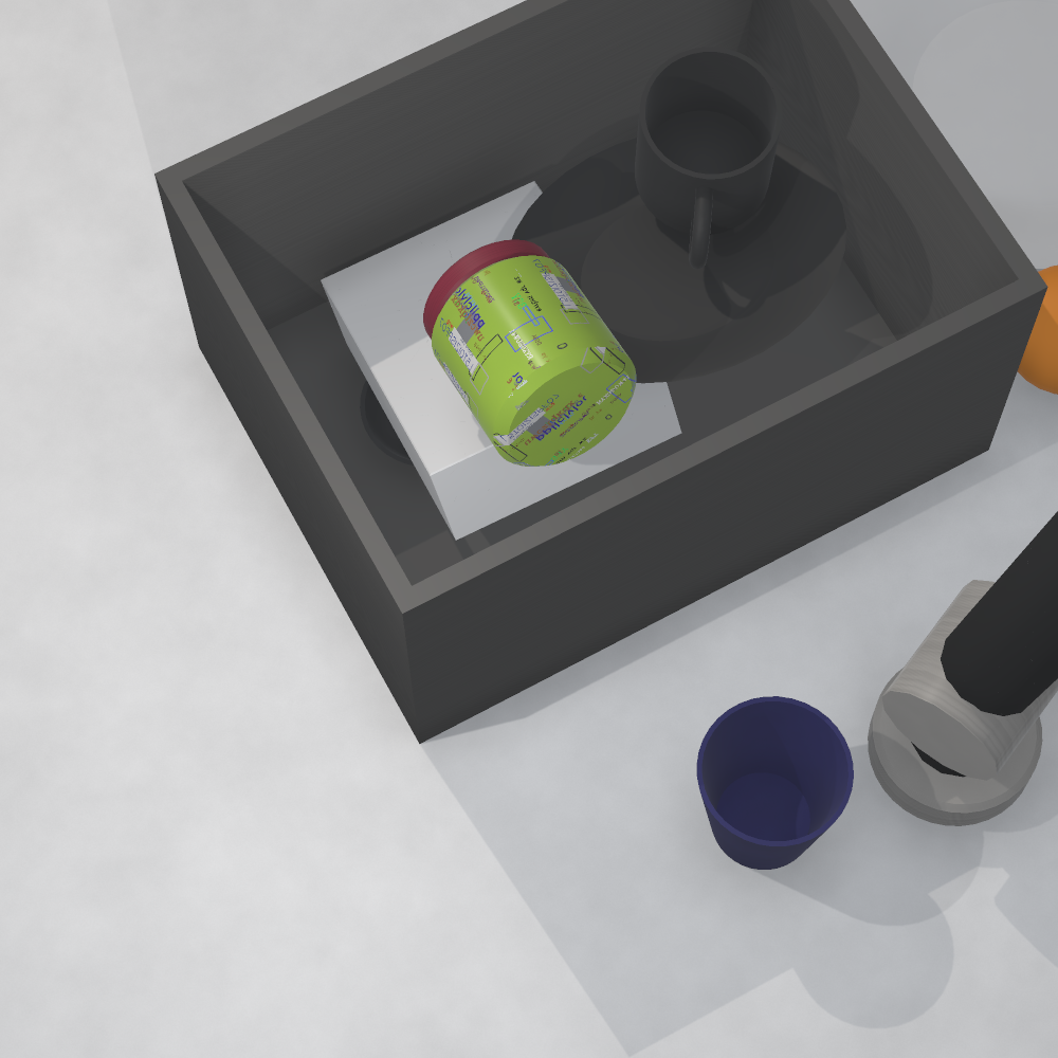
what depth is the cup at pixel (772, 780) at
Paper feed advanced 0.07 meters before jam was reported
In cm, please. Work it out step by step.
Real size ≈ 9.2 cm
Opposite edges: (713, 833), (828, 718)
Apparent size = √((828 − 713)² + (833 − 718)²) = 163 px
Focal length ≈ 2790 px
Depth = focal length × real size / apparent size = 2790 × 9.2 / 163 = 157.5 cm
